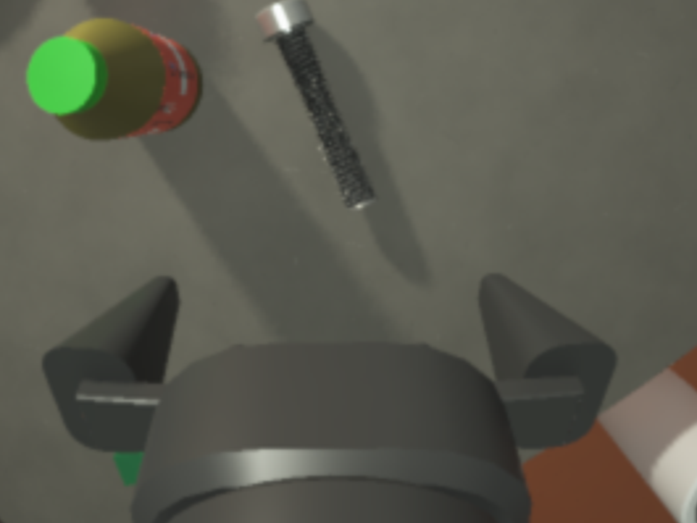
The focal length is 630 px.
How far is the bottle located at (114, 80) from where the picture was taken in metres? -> 0.235 m
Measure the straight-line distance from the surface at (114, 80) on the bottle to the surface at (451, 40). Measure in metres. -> 0.198 m
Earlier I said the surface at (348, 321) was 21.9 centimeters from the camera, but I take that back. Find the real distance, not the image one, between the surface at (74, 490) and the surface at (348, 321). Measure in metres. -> 0.245 m
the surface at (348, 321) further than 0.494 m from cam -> no
